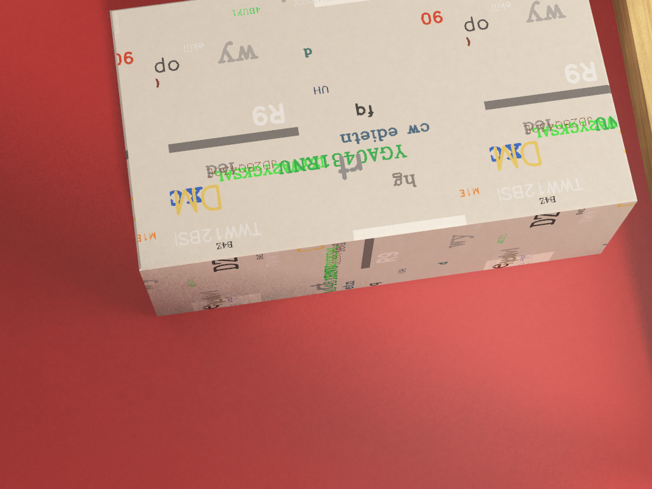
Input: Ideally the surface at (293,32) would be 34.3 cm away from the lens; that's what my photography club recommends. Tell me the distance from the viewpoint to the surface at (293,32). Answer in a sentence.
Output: It's roughly 46.4 cm from the lens.
